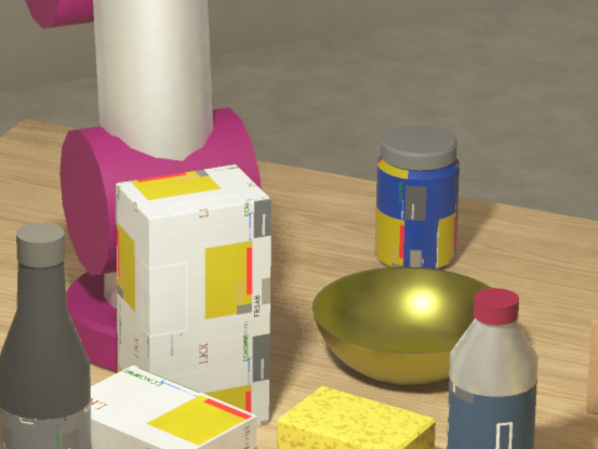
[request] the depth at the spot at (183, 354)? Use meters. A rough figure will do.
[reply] 2.3 m, roughly.
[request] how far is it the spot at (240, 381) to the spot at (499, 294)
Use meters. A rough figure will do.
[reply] Roughly 0.2 m.
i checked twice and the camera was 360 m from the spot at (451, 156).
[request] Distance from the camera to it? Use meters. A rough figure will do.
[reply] I think there's been a mix-up: it looks like 2.5 m, not 360 m.
